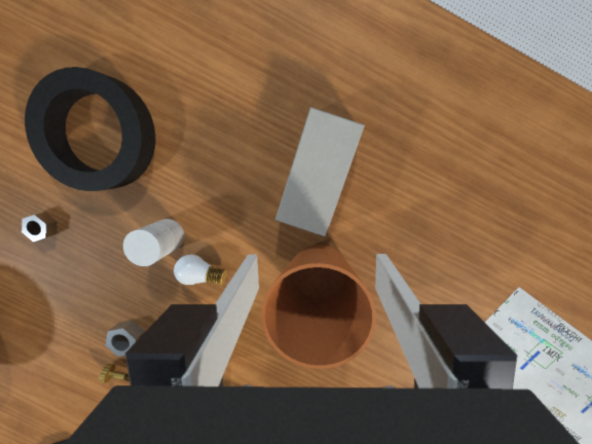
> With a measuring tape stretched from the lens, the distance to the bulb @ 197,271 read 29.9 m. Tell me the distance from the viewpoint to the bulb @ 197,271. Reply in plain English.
That 29.9 m doesn't fit this picture. I'd estimate 29.9 centimeters.
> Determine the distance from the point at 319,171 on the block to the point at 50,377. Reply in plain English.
Looks like 41.6 centimeters.
